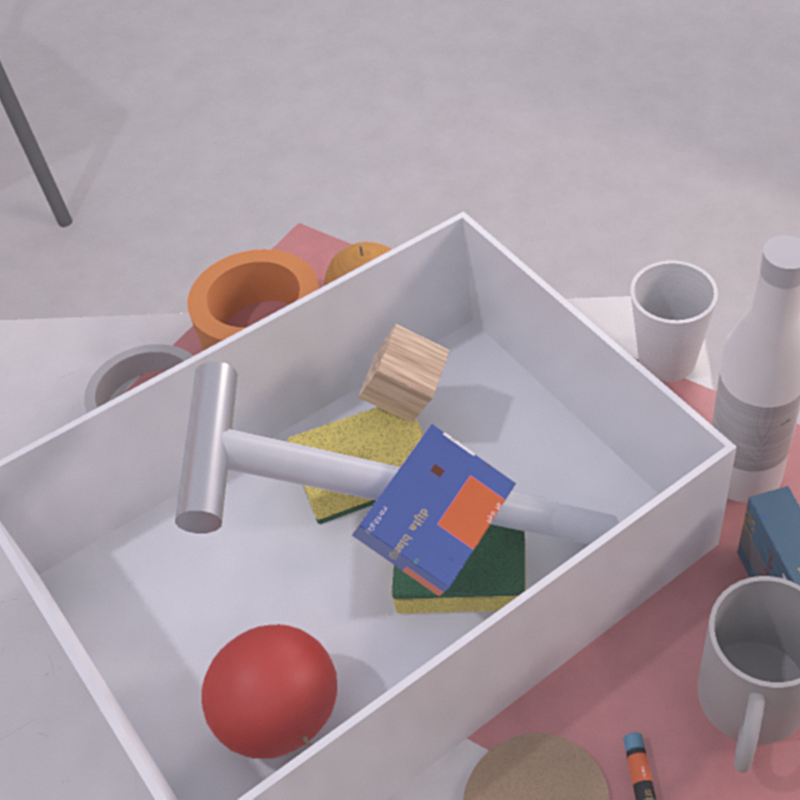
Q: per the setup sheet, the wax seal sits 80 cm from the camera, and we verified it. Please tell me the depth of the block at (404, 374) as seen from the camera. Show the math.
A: Physical size ≈ 4.9 cm
Edges: (374, 359), (435, 388)
Size in pixels = √((435 - 374)² + (388 - 359)²) = 68 px
Focal length ≈ 1140 px
Depth = focal length × physical size / size in pixels = 1140 × 4.9 / 68 = 82.1 cm
